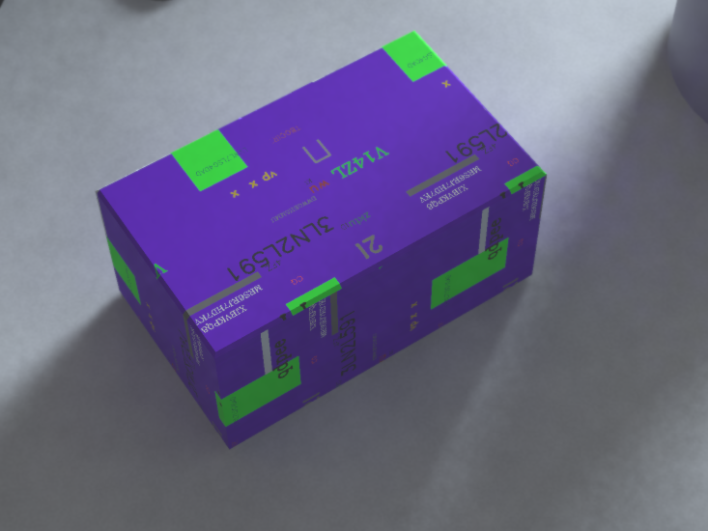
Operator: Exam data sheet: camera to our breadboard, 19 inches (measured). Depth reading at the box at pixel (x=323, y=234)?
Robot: Approximately 12.7 inches.
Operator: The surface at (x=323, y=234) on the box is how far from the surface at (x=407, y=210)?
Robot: Approximately 0.7 inches.
